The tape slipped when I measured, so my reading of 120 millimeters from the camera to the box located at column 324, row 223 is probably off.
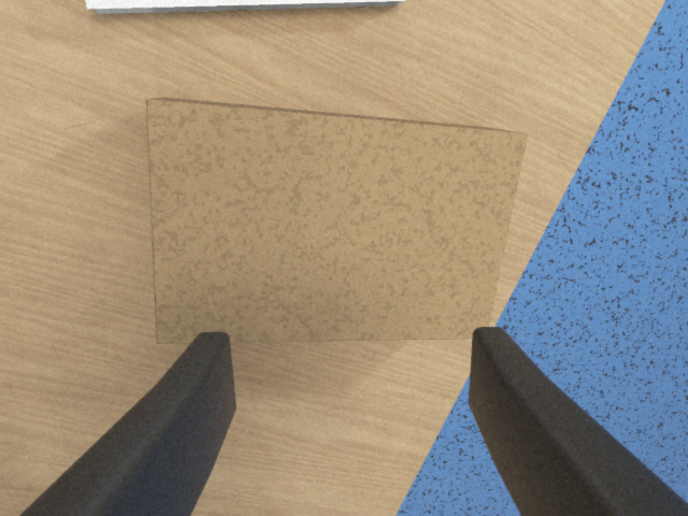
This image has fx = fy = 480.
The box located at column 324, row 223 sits 228 millimeters from the camera.
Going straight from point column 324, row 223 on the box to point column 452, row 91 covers 110 millimeters.
